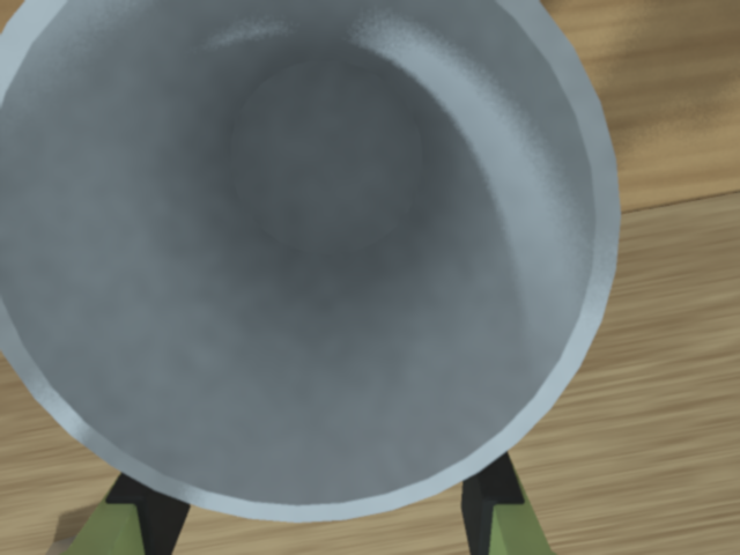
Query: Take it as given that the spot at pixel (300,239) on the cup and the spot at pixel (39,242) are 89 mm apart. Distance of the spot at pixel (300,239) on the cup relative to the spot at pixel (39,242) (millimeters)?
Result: 89 mm.
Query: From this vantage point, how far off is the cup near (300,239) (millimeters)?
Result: 169 mm.
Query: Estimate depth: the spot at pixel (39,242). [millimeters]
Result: 85 mm.
